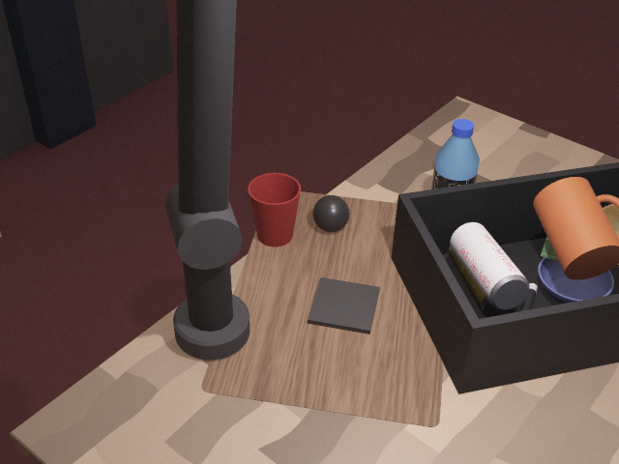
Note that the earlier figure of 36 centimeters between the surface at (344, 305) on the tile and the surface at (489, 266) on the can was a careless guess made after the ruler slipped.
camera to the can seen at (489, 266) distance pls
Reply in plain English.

It's 100 centimeters away.

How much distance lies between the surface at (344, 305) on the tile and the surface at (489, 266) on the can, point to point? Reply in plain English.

Close to 21 centimeters.

